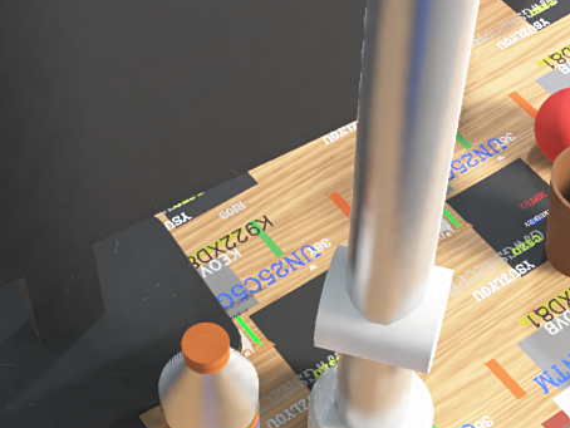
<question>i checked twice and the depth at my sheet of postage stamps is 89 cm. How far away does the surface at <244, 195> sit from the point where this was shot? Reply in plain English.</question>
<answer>I'd say 110.2 cm.</answer>
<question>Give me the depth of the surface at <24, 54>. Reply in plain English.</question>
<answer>Depth: 75.8 cm.</answer>
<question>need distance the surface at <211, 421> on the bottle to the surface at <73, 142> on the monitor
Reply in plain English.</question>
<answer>About 20 cm, straight-line.</answer>
